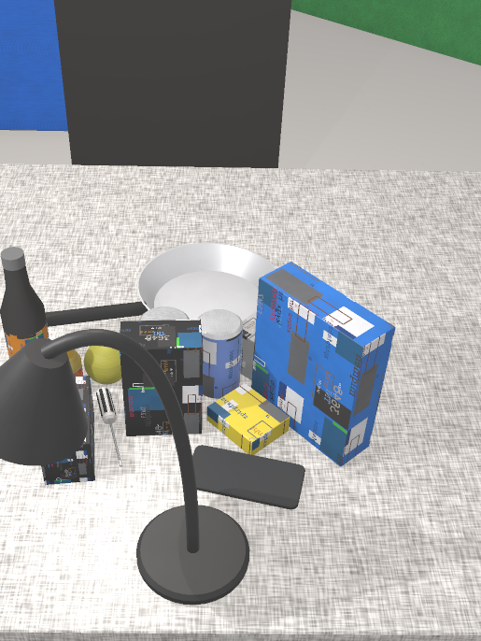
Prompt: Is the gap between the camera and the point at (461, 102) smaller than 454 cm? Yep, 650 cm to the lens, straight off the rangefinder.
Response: no

